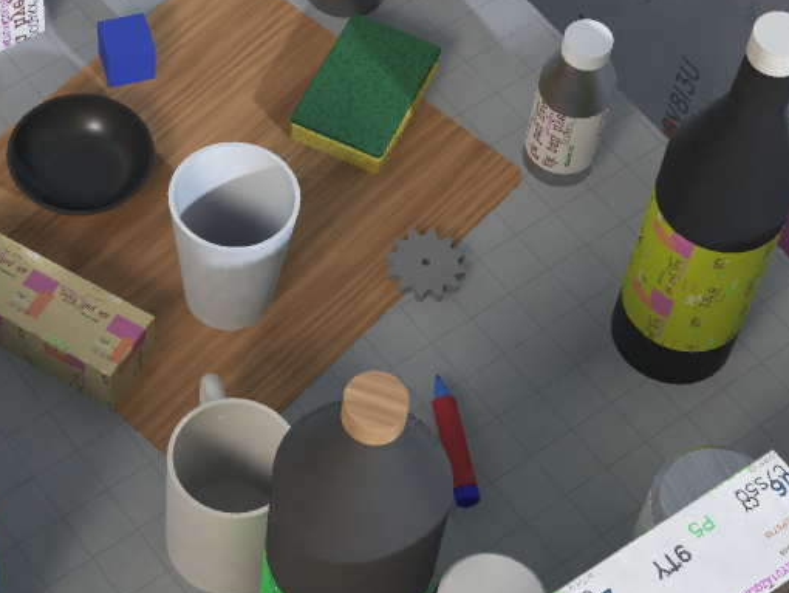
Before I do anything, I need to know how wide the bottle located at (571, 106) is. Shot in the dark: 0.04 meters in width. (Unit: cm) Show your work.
Depth ≈ 140.7 cm
Edges: (535, 93), (607, 111)
Size in pixels = √((607 − 535)² + (111 − 93)²) = 74 px
Focal length ≈ 2240 px
Physical size = depth × size in pixels ÷ focal length = 140.7 × 74 ÷ 2240 = 4.6 cm
